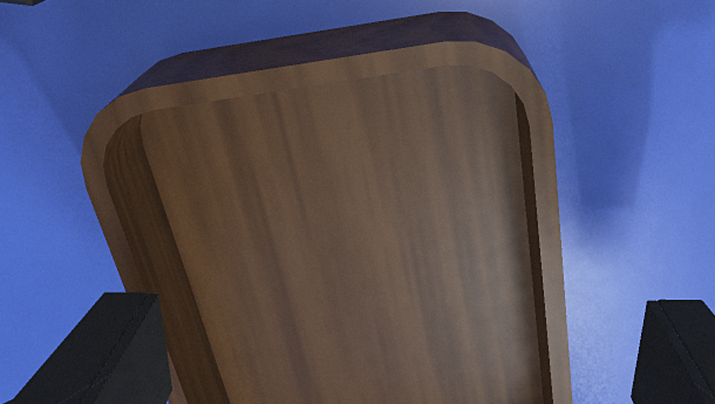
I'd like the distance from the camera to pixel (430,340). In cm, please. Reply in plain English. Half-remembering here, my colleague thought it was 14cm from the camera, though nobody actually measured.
16.2cm or so.

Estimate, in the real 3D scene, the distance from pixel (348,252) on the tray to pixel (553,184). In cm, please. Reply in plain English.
About 4.9cm apart.

